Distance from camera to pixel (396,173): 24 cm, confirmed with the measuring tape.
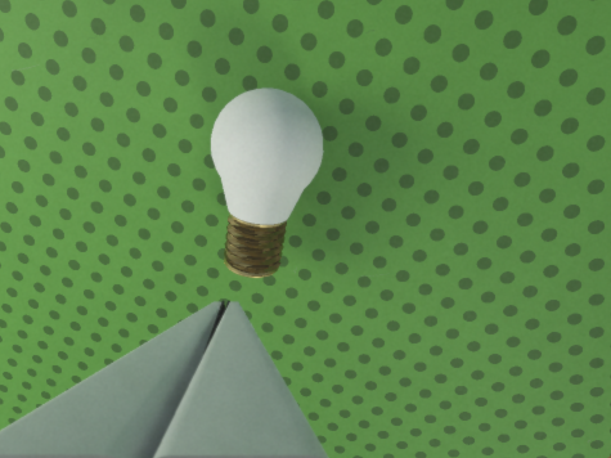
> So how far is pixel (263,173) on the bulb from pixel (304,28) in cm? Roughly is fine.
8 cm
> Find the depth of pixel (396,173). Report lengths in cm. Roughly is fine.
24 cm
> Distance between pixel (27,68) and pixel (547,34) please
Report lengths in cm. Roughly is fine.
28 cm
